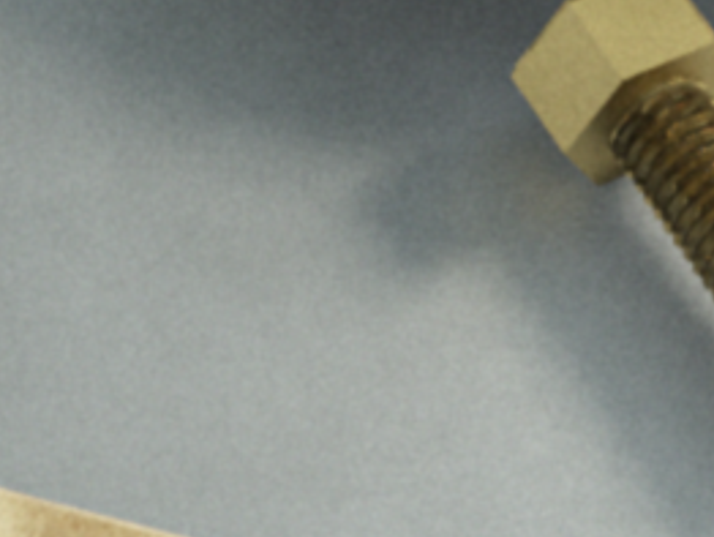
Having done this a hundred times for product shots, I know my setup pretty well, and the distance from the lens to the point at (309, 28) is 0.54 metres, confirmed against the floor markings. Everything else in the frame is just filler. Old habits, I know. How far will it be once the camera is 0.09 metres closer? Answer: 0.45 metres
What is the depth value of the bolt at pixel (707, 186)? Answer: 0.52 metres
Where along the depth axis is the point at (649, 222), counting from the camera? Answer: 0.532 metres
